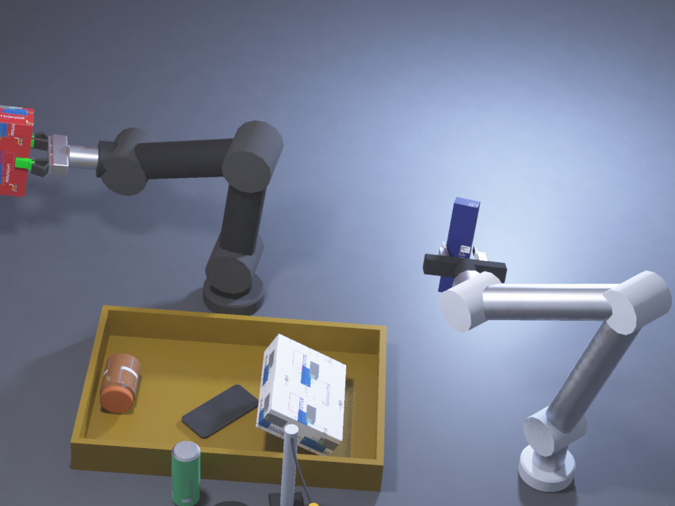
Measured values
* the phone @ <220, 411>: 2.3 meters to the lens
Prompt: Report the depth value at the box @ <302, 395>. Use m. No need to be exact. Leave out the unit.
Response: 2.2

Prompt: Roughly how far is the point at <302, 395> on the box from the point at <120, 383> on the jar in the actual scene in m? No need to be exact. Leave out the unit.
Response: 0.3

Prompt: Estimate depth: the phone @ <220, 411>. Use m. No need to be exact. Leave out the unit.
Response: 2.3

